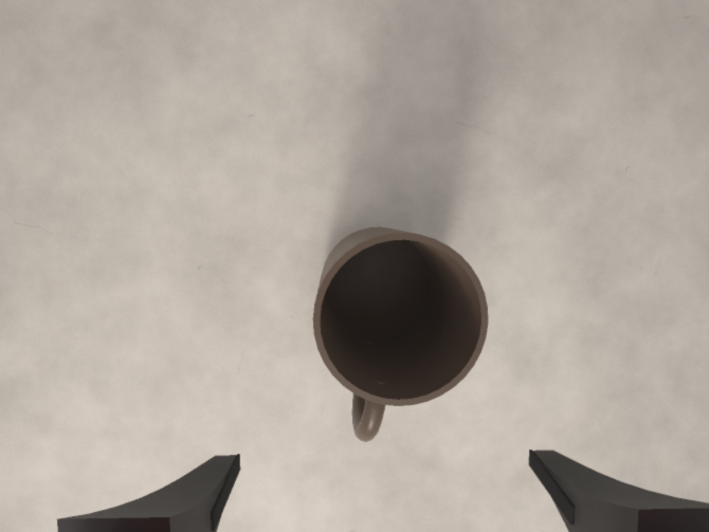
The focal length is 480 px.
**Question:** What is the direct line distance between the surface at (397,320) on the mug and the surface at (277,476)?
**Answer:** approximately 13.6 cm

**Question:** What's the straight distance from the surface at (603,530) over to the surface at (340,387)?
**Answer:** approximately 23.3 cm

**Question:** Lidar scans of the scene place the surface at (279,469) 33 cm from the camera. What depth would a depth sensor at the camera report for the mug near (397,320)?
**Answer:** approximately 31.9 cm

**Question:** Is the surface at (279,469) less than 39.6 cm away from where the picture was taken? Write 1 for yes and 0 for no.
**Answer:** 1

